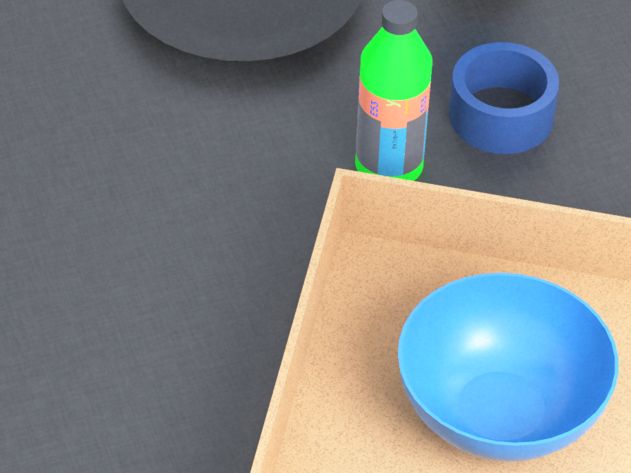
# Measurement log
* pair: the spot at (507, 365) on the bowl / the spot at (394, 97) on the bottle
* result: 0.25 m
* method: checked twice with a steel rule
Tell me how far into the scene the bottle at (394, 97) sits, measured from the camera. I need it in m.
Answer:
around 1.95 m
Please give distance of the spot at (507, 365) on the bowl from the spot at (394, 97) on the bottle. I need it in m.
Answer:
0.25 m
